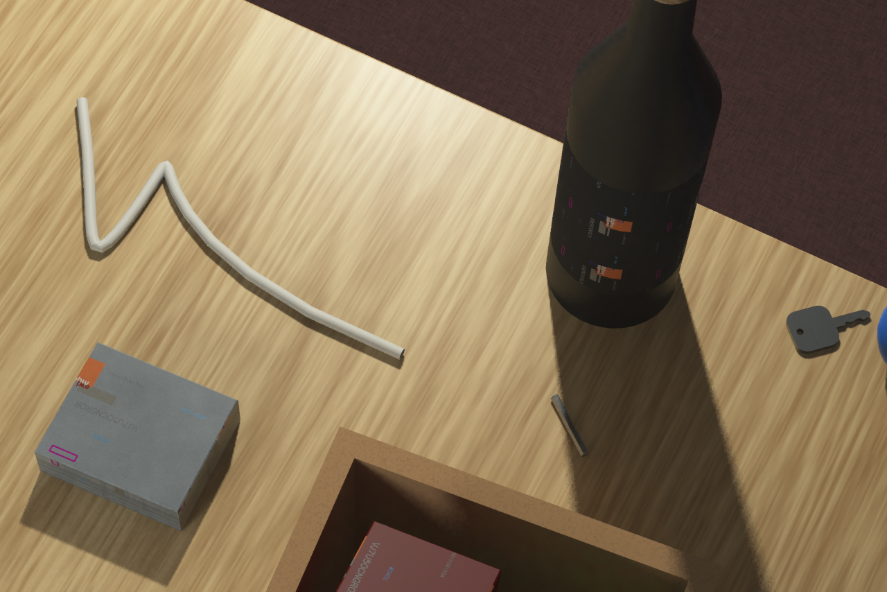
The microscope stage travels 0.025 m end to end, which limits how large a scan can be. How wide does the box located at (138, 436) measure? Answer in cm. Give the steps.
Depth ≈ 125.4 cm
Edges: (62, 403), (214, 467)
Size in the image = sqrt((214 - 62)^2 + (467 - 403)^2) = 165 px
Focal length ≈ 2320 px
Real size = depth * size in the image / focal length = 125.4 * 165 / 2320 = 8.9 cm
